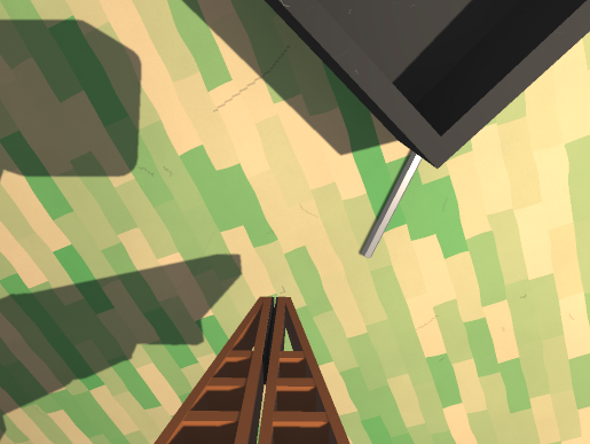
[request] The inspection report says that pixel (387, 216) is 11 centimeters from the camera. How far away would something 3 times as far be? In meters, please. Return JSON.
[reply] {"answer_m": 0.33}
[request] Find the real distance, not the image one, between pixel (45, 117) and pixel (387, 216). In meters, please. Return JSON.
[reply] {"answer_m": 0.107}
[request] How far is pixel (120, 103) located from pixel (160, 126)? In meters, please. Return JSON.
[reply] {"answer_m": 0.013}
